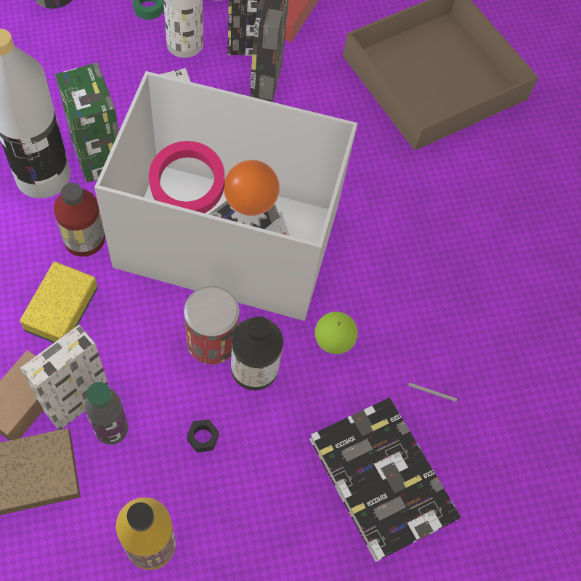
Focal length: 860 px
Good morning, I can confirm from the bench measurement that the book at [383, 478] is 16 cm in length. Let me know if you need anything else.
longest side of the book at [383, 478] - 16 cm
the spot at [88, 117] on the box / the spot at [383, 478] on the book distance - 57.2 cm
